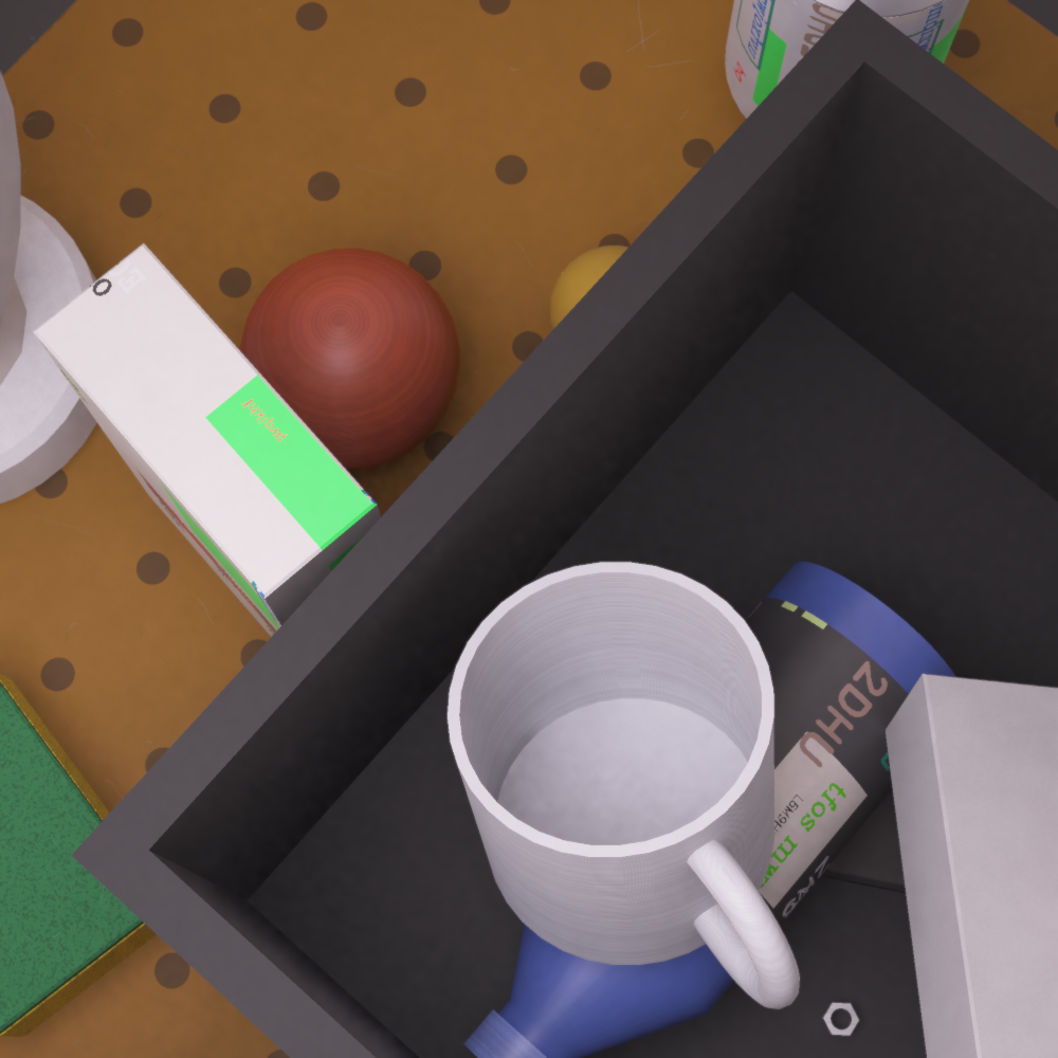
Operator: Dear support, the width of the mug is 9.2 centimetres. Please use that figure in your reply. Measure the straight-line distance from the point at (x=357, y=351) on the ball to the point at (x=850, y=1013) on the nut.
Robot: 30.6 centimetres
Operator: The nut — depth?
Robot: 76.1 centimetres
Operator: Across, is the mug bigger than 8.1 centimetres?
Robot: Yes
